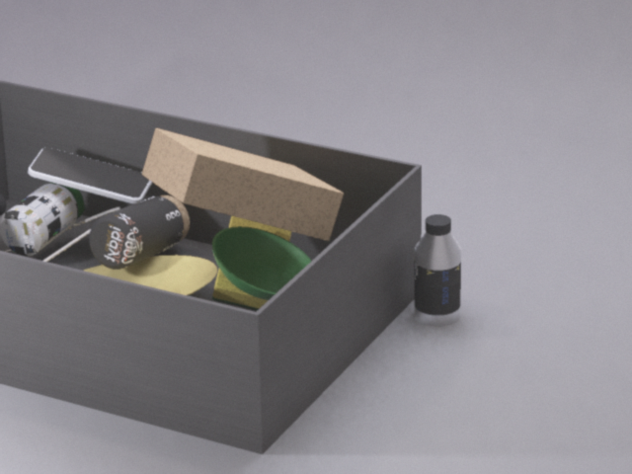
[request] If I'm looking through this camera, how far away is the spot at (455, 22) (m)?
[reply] 3.44 m
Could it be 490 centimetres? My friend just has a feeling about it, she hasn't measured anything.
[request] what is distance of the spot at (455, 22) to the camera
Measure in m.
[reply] 3.44 m
